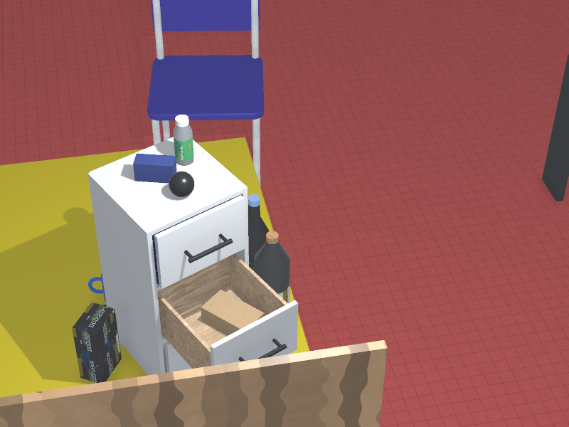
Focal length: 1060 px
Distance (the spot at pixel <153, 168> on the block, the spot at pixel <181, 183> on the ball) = 0.09 meters
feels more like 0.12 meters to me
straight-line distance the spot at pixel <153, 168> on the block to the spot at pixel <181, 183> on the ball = 0.09 meters
